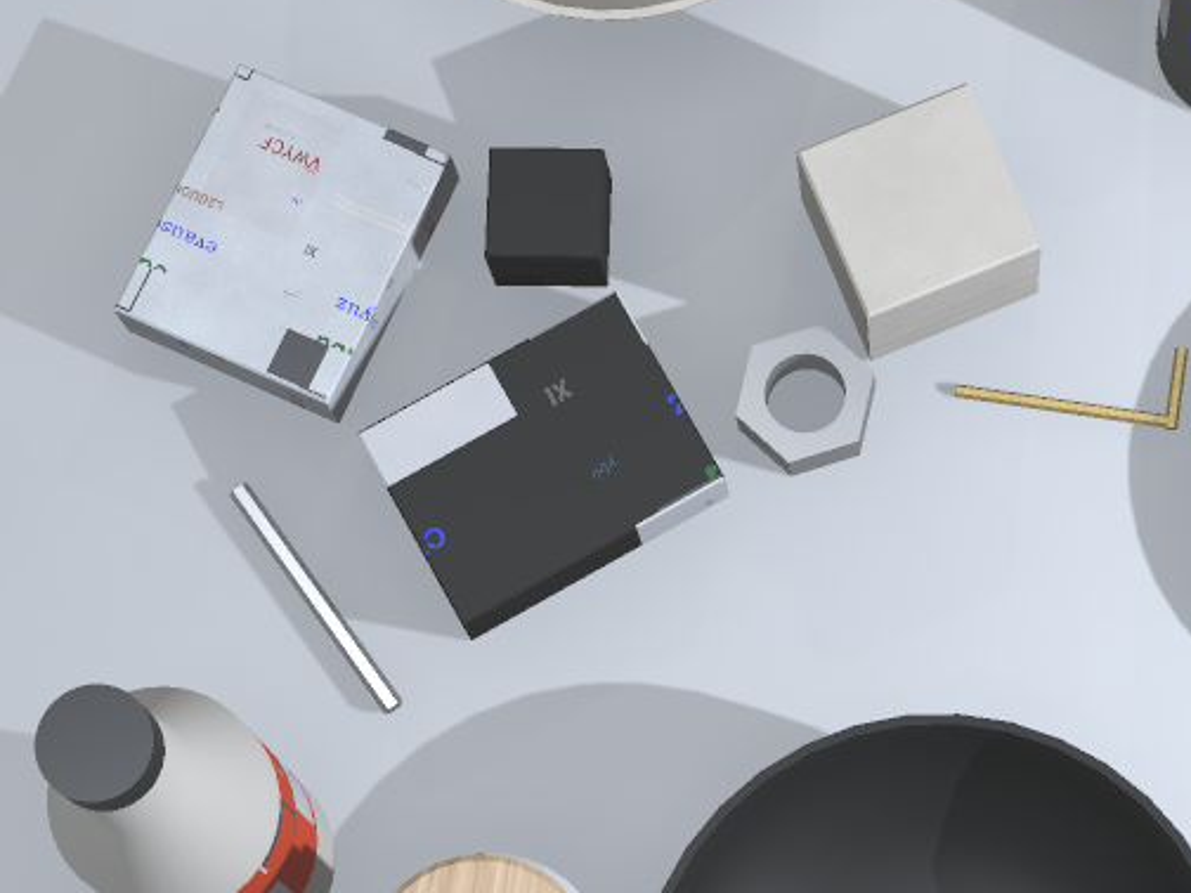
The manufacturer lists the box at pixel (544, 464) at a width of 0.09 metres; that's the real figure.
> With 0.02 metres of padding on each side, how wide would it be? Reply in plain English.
Going by the figure you gave, it's 0.13 metres.
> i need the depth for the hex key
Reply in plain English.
The hex key sits 1.39 metres from the camera.
